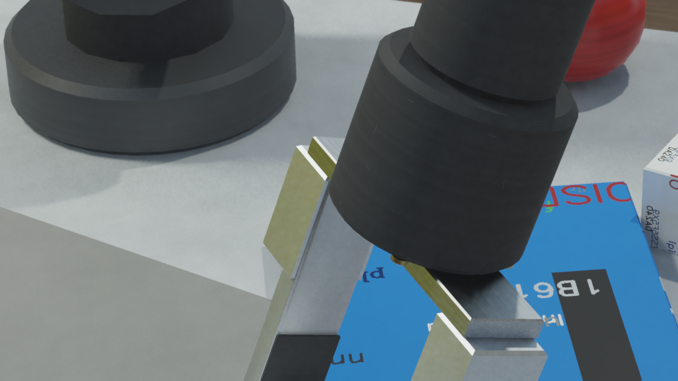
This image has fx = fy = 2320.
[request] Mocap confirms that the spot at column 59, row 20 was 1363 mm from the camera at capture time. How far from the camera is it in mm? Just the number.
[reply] 1363
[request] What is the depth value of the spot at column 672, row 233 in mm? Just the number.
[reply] 1203
